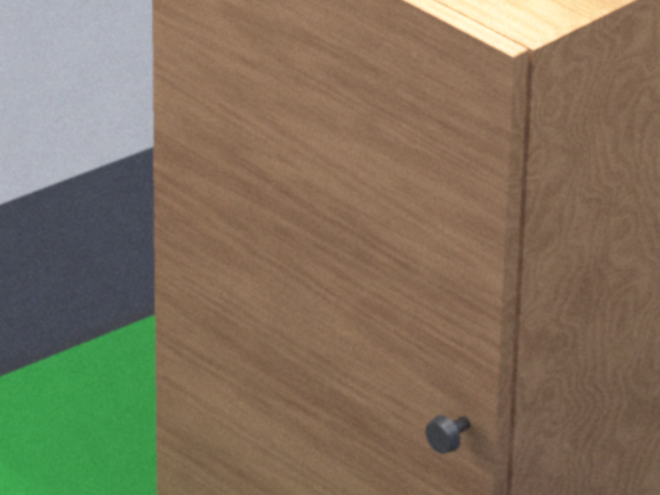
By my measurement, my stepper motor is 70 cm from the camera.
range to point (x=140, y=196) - 467 cm.
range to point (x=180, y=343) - 305 cm.
